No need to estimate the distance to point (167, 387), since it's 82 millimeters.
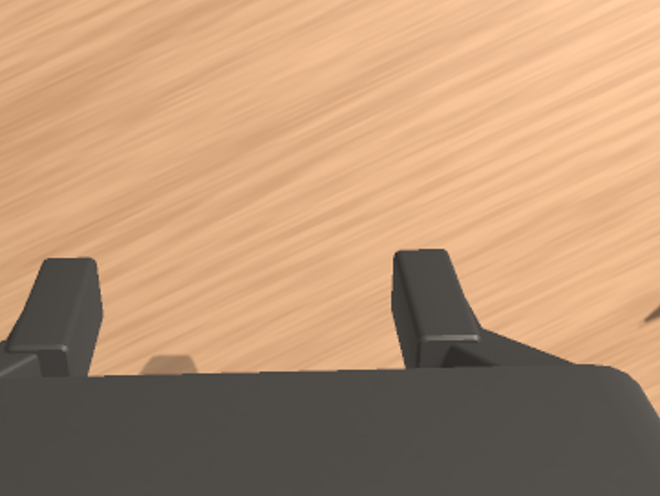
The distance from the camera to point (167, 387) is 82 millimeters.
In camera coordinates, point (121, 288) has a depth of 206 millimeters.
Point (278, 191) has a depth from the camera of 208 millimeters.
